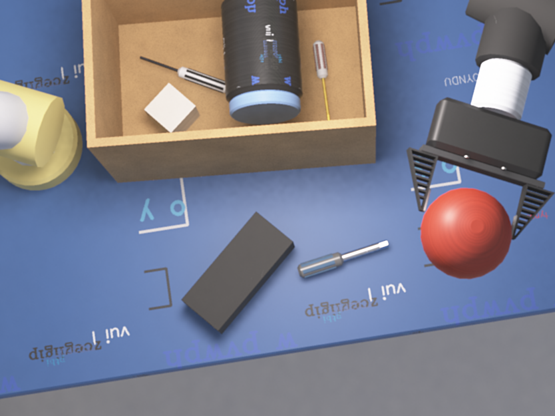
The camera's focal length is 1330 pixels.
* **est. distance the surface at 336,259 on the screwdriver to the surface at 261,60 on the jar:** 0.8 feet
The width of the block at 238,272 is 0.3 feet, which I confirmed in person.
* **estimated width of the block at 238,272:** 0.3 feet
